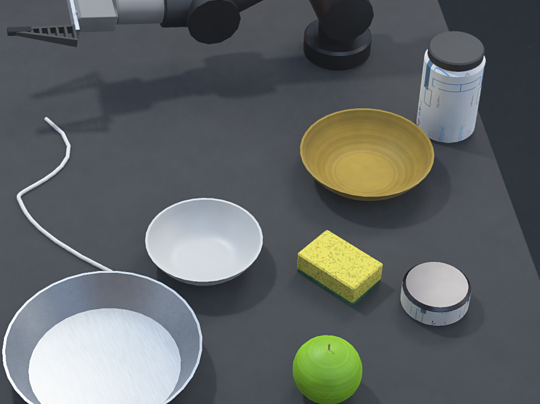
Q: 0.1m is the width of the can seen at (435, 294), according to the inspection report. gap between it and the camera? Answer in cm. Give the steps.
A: Real span ≈ 10.0 cm, as given
Edge pixels: (402, 287), (469, 300)
Span in the image = √((469 − 402)² + (300 − 287)²) = 68 px
Focal length ≈ 1320 px
Distance = focal length × real span ÷ span in the image = 1320 × 10.0 ÷ 68 = 194.1 cm
